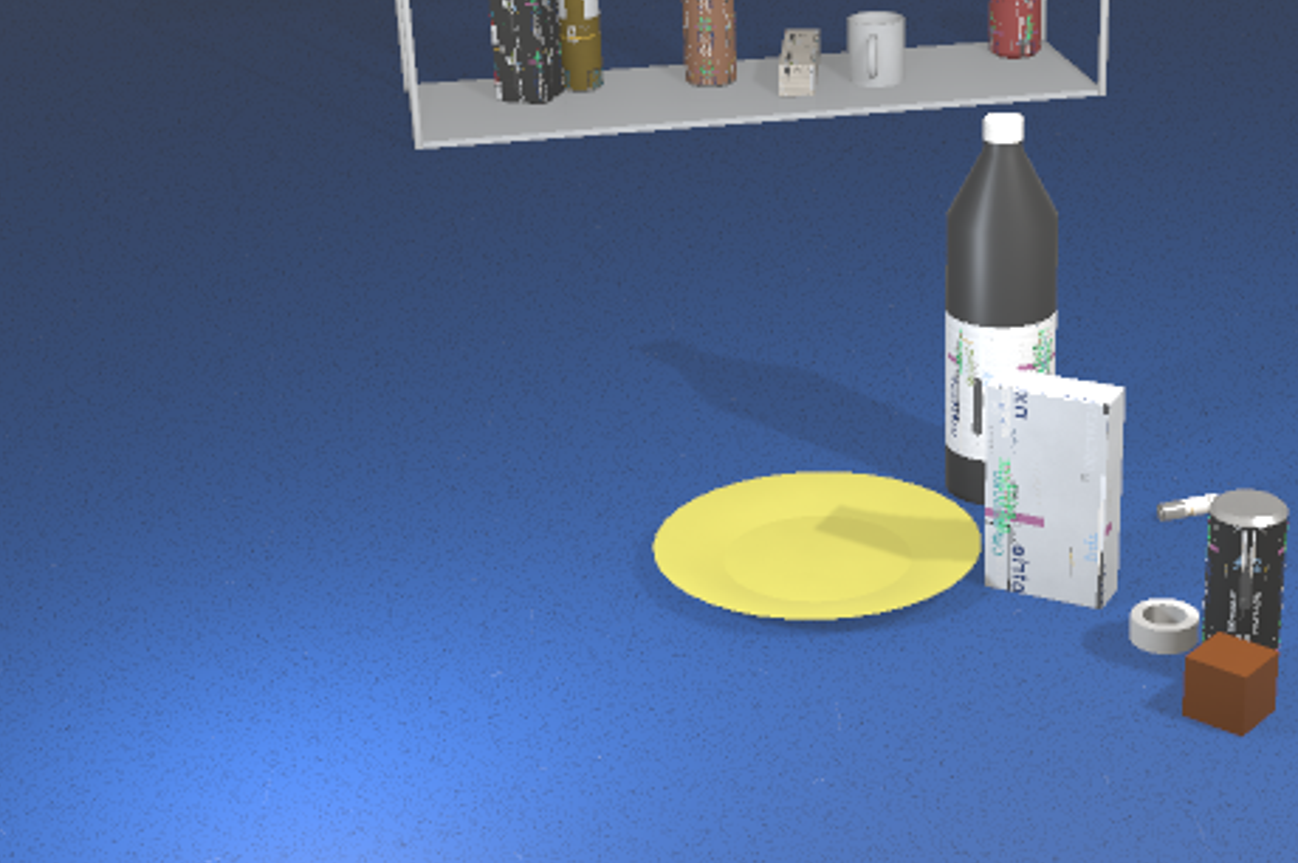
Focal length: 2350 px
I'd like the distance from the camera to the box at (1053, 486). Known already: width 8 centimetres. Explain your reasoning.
Real size = 8.0 cm, as given
Endpoints: (986, 486), (1118, 491)
Size in the image = √((1118 - 986)² + (491 - 486)²) = 132 px
Distance from the camera = focal length × real size / size in the image = 2350 × 8.0 / 132 = 142.4 cm
